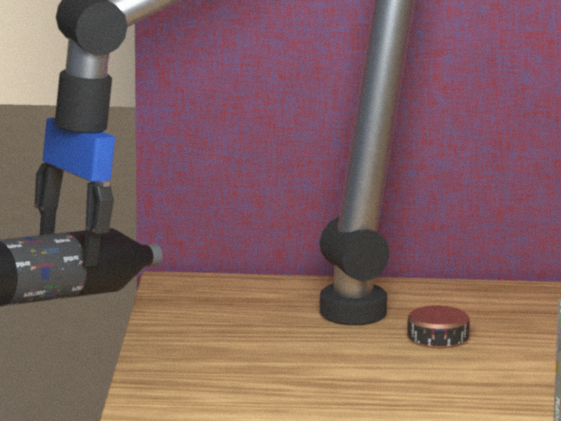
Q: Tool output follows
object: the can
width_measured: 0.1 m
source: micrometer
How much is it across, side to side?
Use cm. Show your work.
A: True size ≈ 10.0 cm, as given
Answer: 10.0 cm
